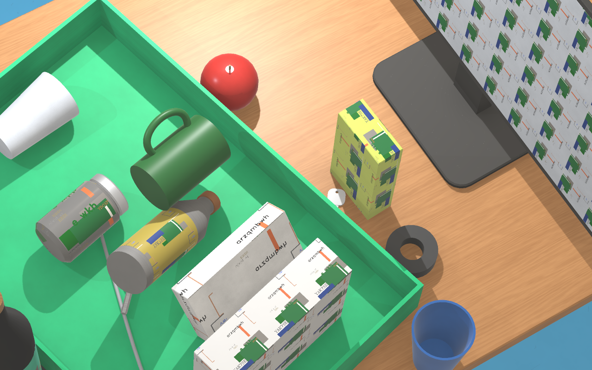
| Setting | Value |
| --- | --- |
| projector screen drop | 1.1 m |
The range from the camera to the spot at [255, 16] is 2.5 m.
